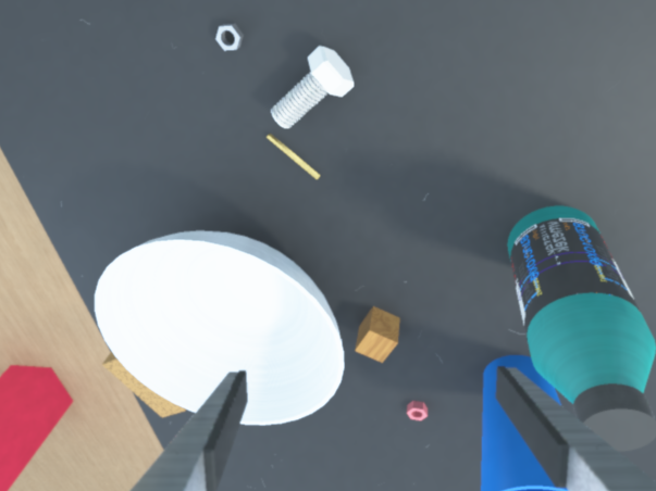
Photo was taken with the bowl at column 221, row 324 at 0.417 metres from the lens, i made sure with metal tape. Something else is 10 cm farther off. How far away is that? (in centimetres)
51.7 cm
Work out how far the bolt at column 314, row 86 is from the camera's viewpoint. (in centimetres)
26.8 cm
